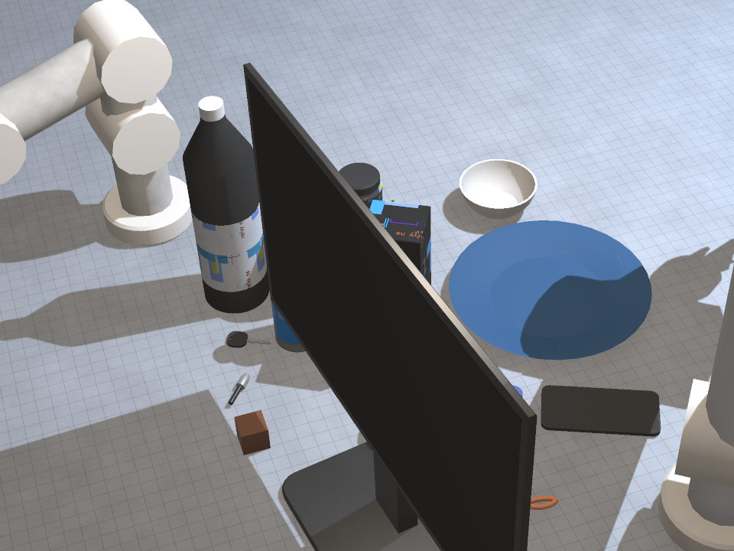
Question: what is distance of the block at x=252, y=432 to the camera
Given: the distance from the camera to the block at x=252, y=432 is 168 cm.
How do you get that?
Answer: Distance from the camera ≈ 168.0 cm (your figure)
Answer: 168.0 cm
